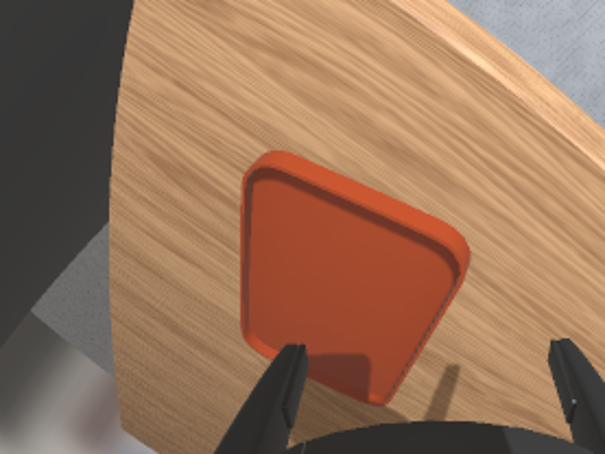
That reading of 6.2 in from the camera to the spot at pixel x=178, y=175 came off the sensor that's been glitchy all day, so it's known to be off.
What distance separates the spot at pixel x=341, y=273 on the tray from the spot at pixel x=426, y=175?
~3.4 in.
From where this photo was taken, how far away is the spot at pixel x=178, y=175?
~11.2 in.
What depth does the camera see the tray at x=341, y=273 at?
~10.5 in.
